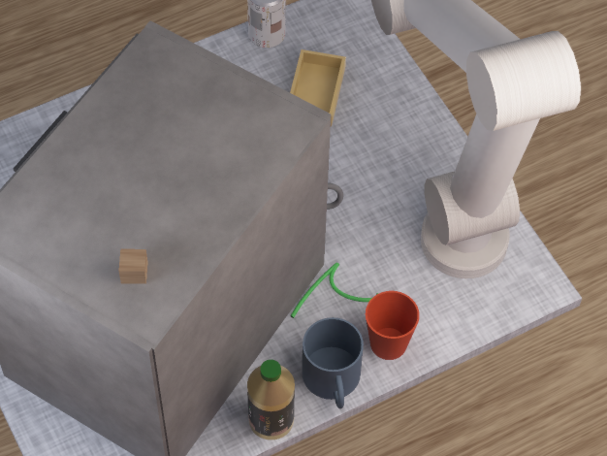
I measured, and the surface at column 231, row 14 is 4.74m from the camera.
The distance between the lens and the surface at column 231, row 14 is 4.74m.
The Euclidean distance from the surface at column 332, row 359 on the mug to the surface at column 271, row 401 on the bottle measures 0.24m.
